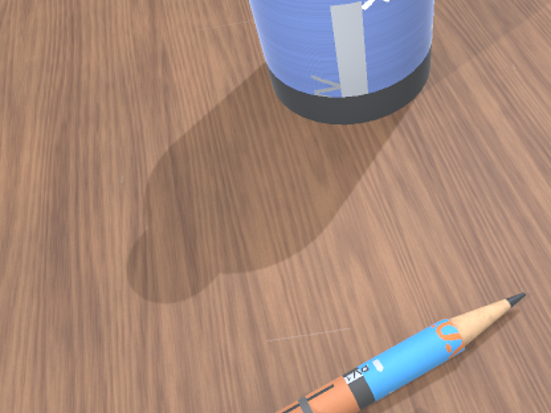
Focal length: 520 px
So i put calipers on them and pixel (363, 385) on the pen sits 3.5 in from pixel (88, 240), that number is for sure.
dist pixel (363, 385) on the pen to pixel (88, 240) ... 3.5 in
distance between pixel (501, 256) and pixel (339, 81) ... 2.5 in
